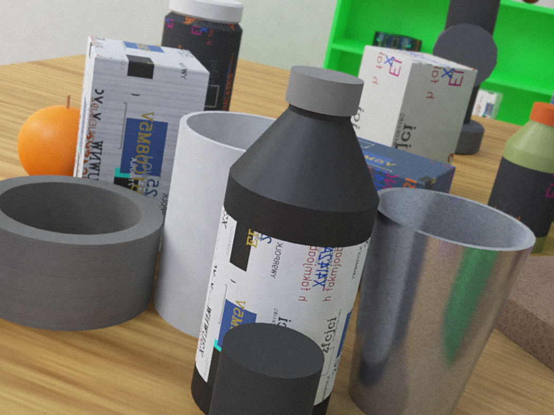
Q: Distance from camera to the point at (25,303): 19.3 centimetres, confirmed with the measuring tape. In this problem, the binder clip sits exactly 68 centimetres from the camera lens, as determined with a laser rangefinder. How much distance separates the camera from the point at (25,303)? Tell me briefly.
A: 19.3 centimetres, as you mentioned.
